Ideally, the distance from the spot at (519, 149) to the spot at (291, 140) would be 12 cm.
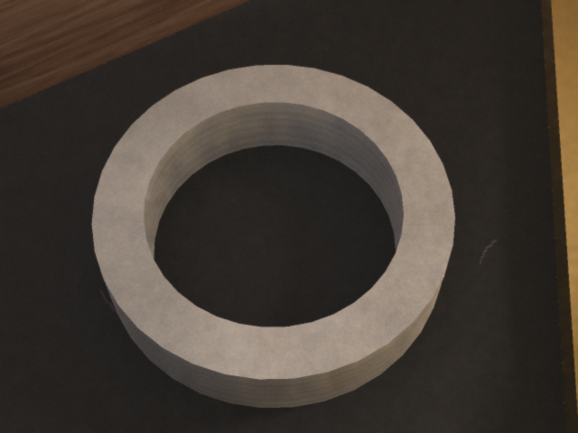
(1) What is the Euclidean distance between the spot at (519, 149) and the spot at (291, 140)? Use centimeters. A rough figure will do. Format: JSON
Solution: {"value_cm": 8}
